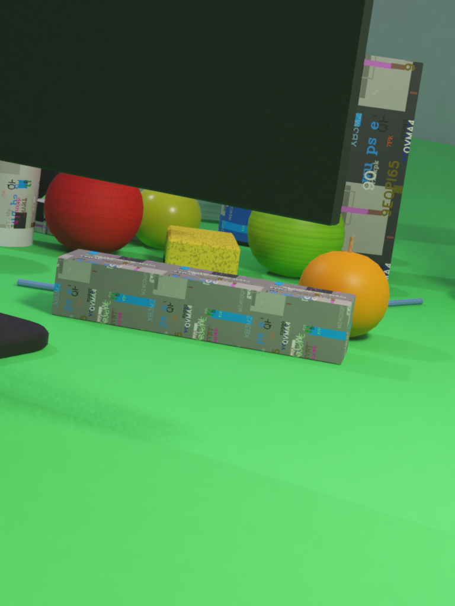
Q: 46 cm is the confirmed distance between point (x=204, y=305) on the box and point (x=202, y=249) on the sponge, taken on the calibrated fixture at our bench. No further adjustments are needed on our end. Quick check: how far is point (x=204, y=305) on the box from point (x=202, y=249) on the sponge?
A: You said it's 46 cm.
